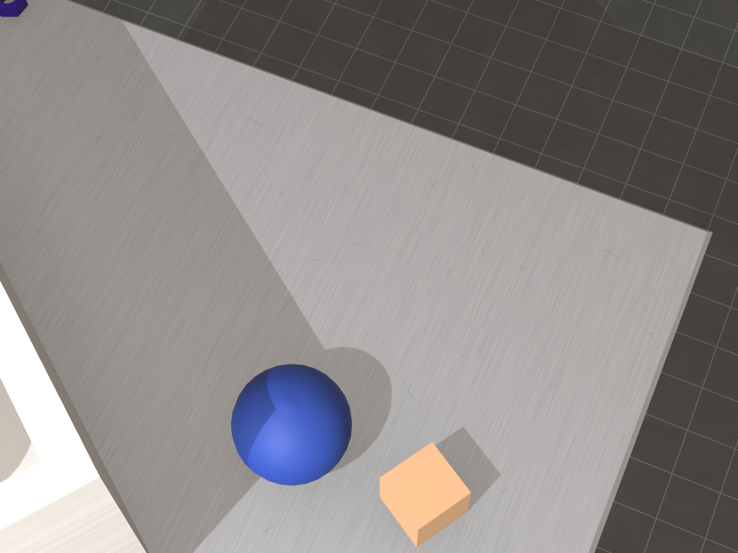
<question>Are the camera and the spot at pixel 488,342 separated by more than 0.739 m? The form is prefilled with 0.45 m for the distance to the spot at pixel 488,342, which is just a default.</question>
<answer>no</answer>
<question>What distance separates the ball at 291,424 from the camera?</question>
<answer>Approximately 0.45 m.</answer>
